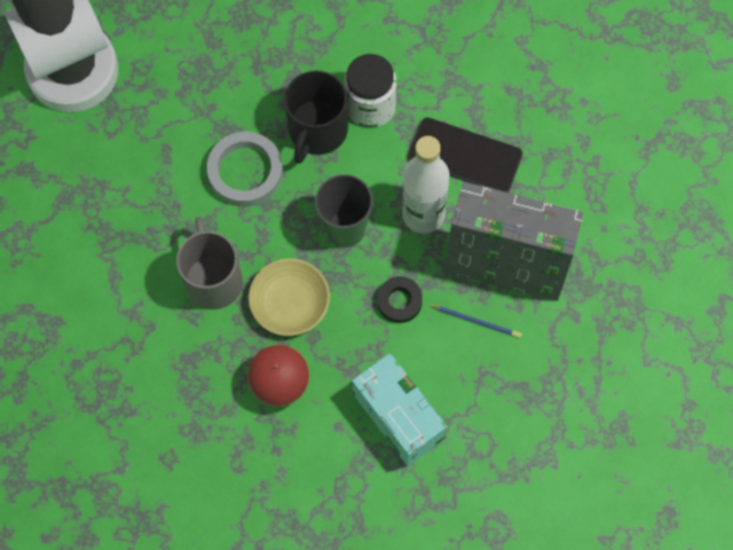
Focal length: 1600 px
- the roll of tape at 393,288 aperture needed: 0.06m
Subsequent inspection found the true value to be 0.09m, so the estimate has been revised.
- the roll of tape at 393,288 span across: 0.09m
